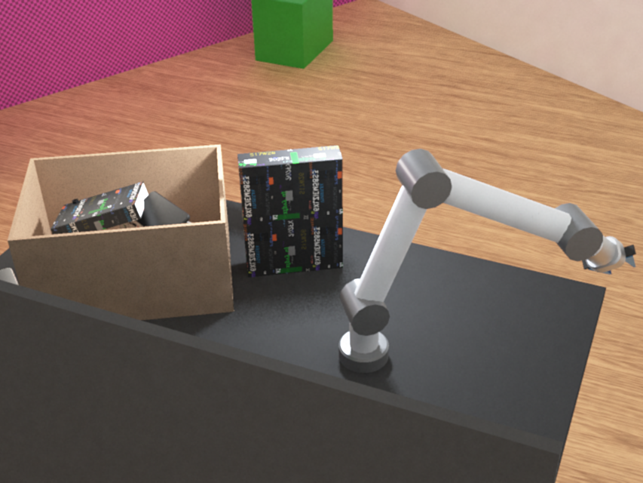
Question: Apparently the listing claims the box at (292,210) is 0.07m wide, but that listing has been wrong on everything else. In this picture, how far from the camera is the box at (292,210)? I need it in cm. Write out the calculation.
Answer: Real size ≈ 20.4 cm
Opposite edges: (243, 215), (342, 207)
Apparent size = √((342 - 243)² + (215 - 207)²) = 99 px
Focal length ≈ 880 px
Distance from the camera = focal length × real size / apparent size = 880 × 20.4 / 99 = 181.3 cm
